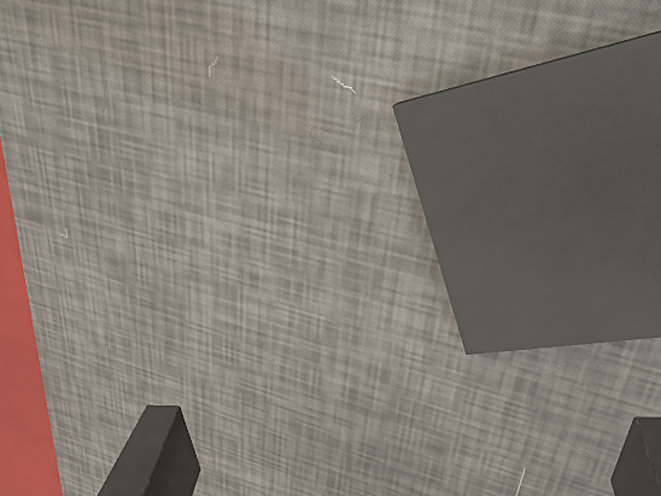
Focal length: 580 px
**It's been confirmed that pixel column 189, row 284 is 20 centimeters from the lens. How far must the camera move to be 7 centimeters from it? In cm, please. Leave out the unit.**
13

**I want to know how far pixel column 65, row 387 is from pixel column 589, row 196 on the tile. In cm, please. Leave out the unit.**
21.5

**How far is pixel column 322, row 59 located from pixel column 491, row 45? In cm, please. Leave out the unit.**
4.3

